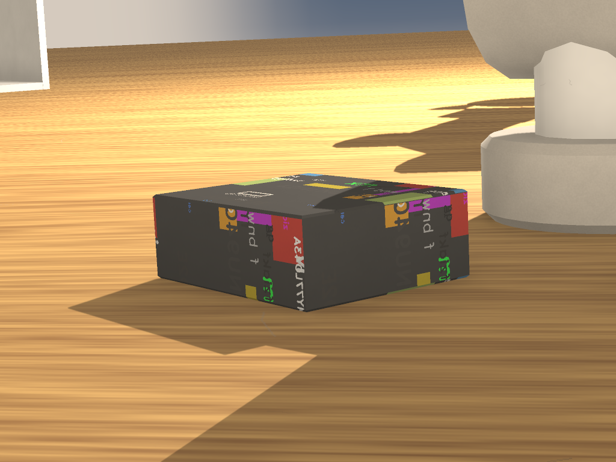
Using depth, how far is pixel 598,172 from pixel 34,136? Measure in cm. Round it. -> It comes to 69 cm.
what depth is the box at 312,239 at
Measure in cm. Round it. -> Estimated at 40 cm.
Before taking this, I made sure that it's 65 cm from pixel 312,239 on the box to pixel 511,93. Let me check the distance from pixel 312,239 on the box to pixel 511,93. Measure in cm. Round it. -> 65 cm
